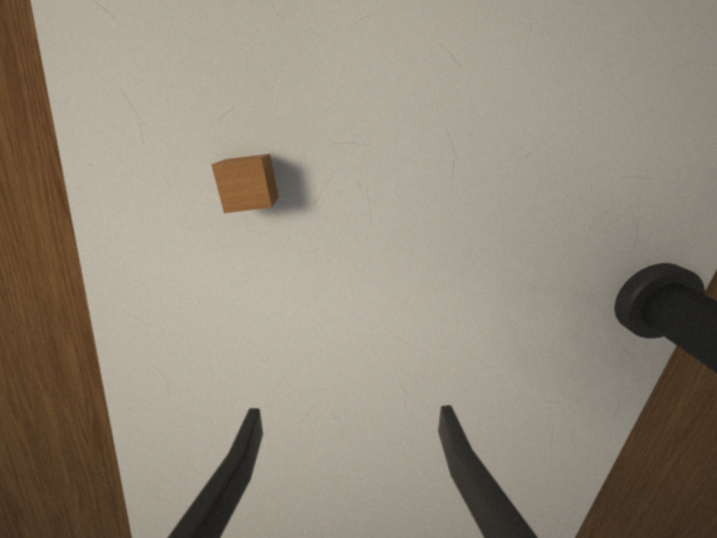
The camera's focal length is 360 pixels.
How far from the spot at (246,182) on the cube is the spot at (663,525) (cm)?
255.4cm
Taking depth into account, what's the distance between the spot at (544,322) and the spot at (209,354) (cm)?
39.9cm or so.
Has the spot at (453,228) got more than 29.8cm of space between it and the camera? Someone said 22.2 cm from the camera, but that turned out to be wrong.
yes
